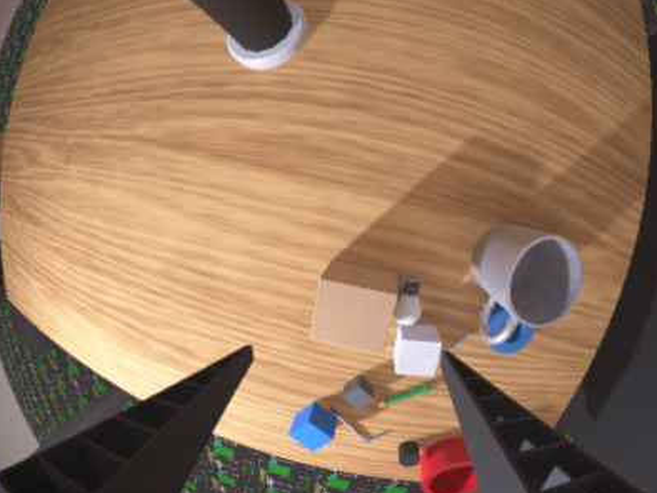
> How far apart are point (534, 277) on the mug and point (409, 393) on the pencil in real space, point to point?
19.6 centimeters
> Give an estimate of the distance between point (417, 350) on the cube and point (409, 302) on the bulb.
4.9 centimeters
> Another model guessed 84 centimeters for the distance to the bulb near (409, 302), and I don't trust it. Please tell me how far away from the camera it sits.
27.2 centimeters
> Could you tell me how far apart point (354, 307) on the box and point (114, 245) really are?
35.4 centimeters
